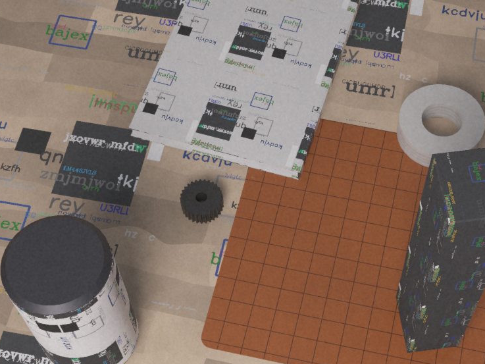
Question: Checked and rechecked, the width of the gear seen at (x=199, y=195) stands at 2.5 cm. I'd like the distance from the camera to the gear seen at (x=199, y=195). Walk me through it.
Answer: True size ≈ 2.5 cm (as stated)
Edge pixels: (181, 204), (222, 198)
Size in the image = sqrt((222 - 181)^2 + (204 - 198)^2) = 41 px
Focal length ≈ 940 px
Distance = focal length * true size / size in the image = 940 * 2.5 / 41 = 57.3 cm
